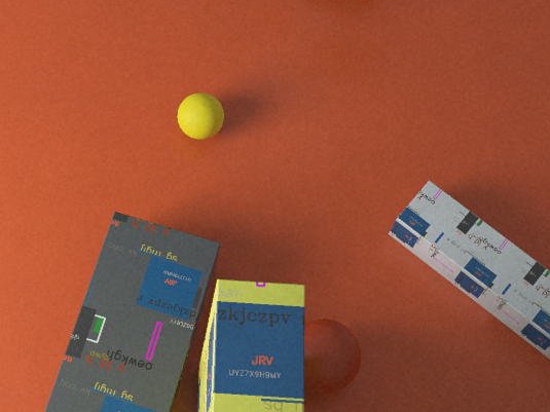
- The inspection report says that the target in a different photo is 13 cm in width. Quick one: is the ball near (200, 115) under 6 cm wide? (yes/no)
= yes
